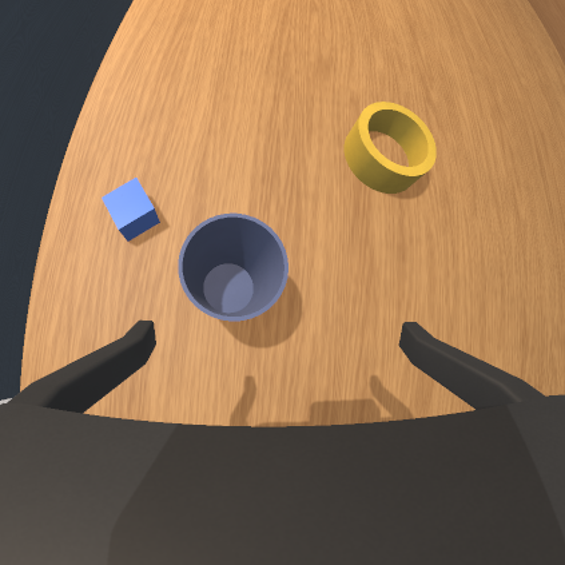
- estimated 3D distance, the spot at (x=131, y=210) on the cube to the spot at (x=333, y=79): 12 in
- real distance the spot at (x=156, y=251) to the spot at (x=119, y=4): 46 in
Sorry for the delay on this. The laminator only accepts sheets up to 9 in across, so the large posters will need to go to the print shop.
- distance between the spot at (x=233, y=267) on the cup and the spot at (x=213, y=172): 4 in
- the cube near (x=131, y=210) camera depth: 12 in
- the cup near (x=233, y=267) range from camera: 13 in
